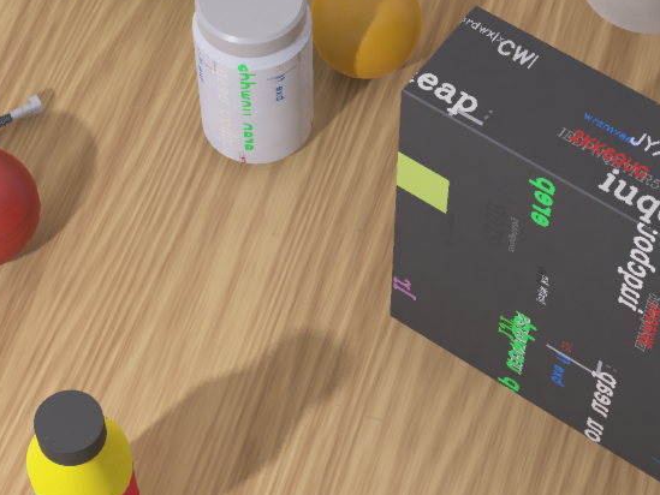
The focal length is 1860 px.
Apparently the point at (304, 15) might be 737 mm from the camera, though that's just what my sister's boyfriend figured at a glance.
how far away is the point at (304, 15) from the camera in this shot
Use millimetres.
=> 919
